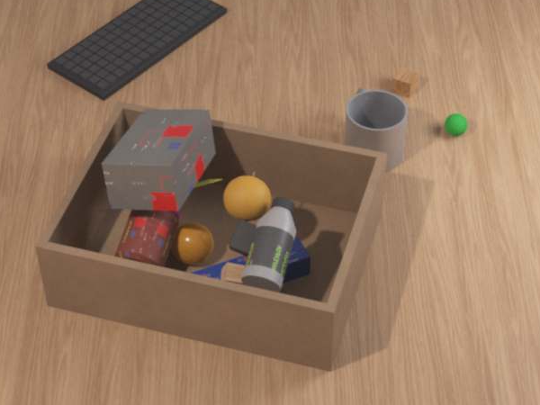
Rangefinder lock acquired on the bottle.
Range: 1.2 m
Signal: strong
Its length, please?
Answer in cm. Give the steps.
Distance from the camera = 120.0 cm, as given
Endpoints: (259, 288), (285, 198)
Span in pixels = sqrt((285 - 259)^2 + (288 - 198)^2) = 94 px
Focal length ≈ 1250 px
Actual span = distance from the camera * span in pixels / focal length = 120.0 * 94 / 1250 = 9.0 cm
